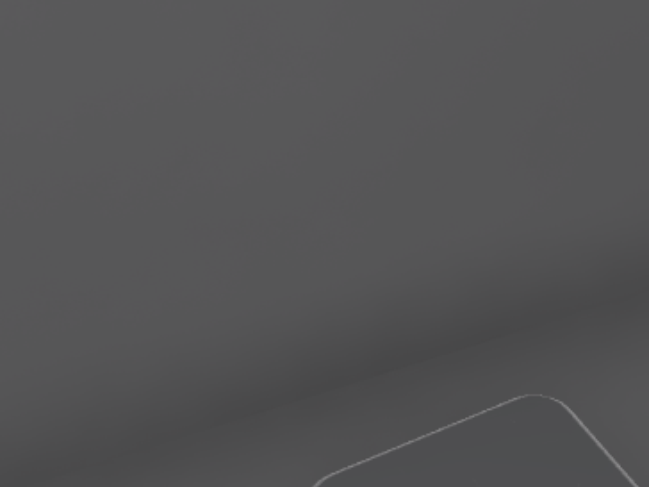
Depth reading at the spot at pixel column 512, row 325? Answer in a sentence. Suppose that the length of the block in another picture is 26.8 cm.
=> Its depth is about 37.8 cm.
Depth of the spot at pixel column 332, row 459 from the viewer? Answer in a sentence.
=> I'd say 34.8 cm.
